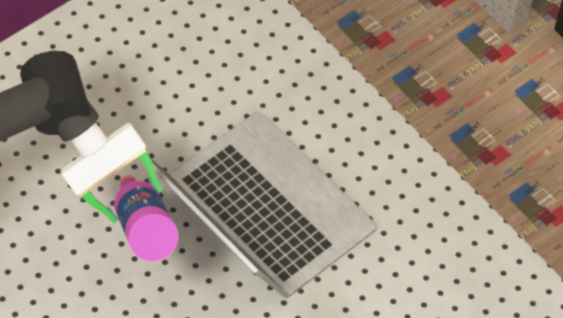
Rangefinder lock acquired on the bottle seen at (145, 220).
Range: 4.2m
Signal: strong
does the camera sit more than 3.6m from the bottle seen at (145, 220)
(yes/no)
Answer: Yes
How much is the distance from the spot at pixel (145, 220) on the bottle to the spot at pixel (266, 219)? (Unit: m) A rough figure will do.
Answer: Straight line: 0.6m.
